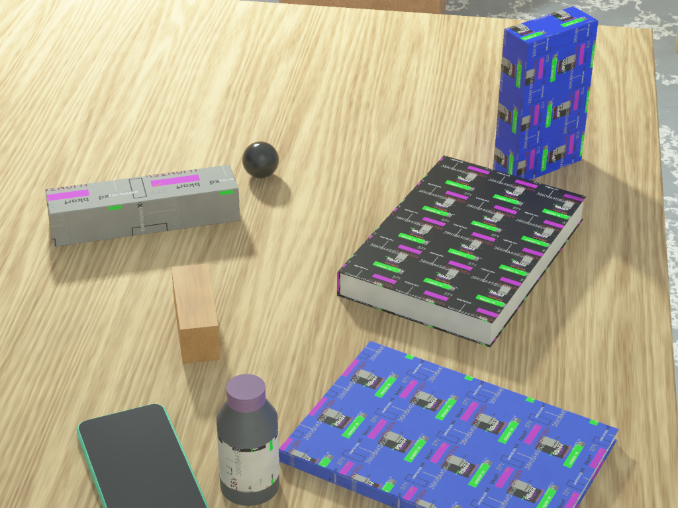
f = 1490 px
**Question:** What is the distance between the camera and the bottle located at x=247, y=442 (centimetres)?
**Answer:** Approximately 114.4 cm

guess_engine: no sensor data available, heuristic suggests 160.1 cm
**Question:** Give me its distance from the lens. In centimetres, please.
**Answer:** Approximately 114.4 cm

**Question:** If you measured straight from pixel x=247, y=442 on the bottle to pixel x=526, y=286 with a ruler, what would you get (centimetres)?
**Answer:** Approximately 37 cm

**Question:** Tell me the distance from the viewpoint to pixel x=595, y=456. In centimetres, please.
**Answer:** Approximately 121.3 cm

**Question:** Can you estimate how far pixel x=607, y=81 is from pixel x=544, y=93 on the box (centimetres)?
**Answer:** Approximately 25.4 cm

